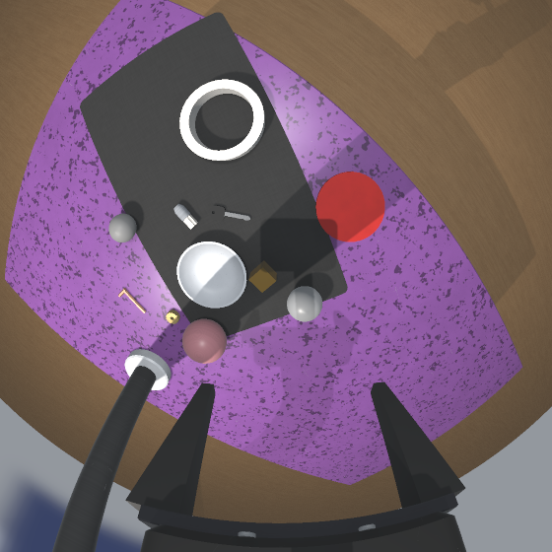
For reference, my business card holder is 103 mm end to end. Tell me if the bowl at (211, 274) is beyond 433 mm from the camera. no
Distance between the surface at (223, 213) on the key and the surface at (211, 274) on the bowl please around 87 mm
